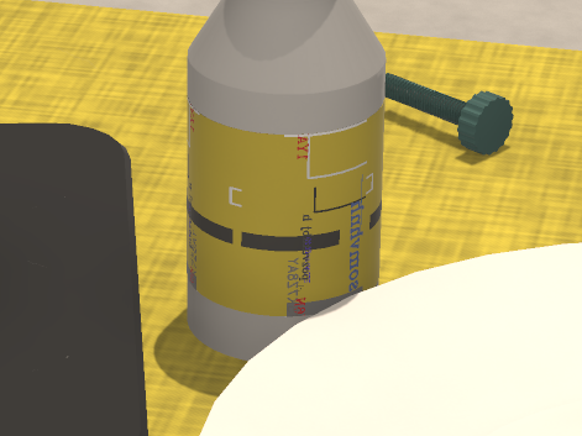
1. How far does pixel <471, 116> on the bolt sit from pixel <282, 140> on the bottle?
Going straight from pixel <282, 140> on the bottle to pixel <471, 116> on the bolt covers 157mm.
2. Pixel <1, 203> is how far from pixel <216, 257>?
Taking depth into account, pixel <216, 257> and pixel <1, 203> are 99mm apart.
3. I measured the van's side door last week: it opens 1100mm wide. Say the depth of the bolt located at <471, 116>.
Relative to the camera, the bolt located at <471, 116> sits at a depth of 961mm.
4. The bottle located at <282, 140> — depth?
The camera is separated from the bottle located at <282, 140> by 816mm.
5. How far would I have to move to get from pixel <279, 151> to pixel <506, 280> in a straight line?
The 3D distance between pixel <279, 151> and pixel <506, 280> comes to 80mm.
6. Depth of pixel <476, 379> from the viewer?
The depth of pixel <476, 379> is 822mm.
